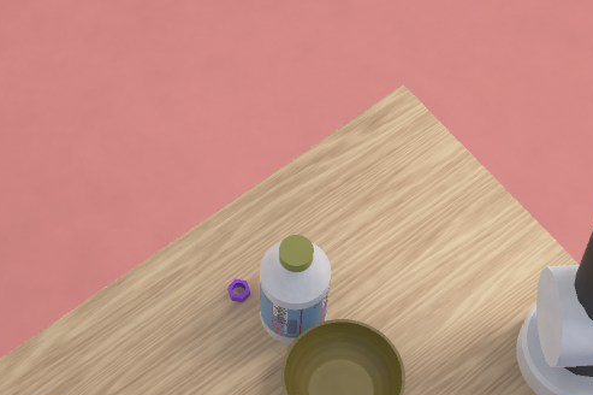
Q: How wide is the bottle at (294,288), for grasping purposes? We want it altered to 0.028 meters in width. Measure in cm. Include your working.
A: Depth ≈ 110.3 cm
Edges: (260, 289), (328, 289)
Span in the image = 328 − 260 = 68 px
Focal length ≈ 1250 px
Real span = depth × span in the image ÷ focal length = 110.3 × 68 ÷ 1250 = 6.0 cm
